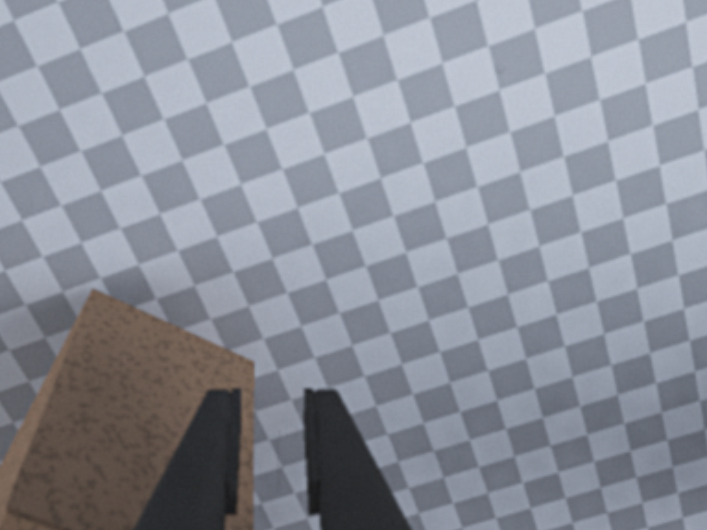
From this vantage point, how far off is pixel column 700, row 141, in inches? 9
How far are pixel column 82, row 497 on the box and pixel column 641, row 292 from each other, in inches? 6.8
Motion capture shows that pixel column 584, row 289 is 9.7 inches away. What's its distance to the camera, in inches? 9.7
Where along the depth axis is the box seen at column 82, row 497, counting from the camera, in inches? 6.3
